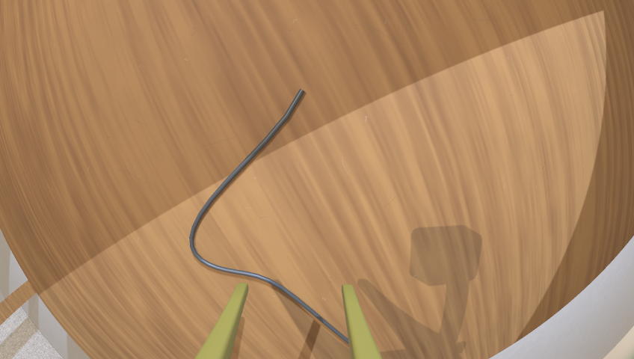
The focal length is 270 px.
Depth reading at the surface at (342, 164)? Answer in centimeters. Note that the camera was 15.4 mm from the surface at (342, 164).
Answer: 15.4 mm can't be right. It looks like about 15.4 cm.
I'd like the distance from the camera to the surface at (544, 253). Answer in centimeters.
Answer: 17.4 cm.
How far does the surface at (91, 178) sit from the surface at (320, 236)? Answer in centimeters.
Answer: 18 cm.
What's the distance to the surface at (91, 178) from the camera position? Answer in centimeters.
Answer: 15.6 cm.
